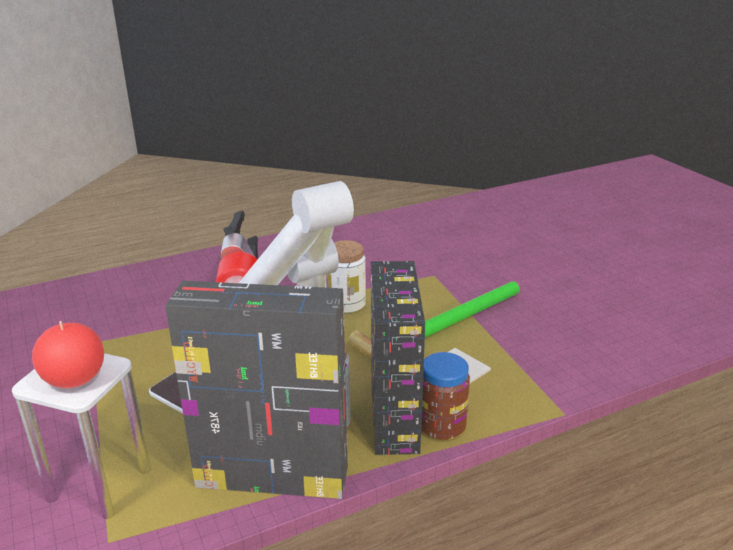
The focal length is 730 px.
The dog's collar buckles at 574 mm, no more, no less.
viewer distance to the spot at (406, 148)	4062 mm
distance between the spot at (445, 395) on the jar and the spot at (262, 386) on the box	256 mm
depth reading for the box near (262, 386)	833 mm
